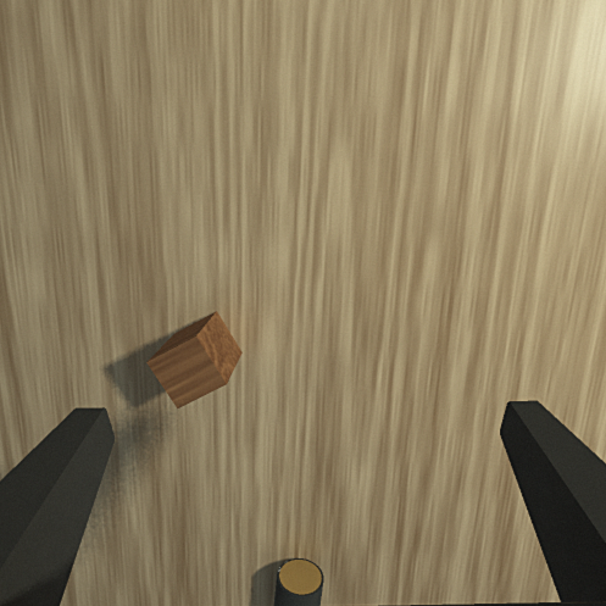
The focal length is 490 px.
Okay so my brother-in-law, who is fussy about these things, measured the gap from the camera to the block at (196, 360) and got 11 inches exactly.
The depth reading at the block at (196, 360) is 11 inches.
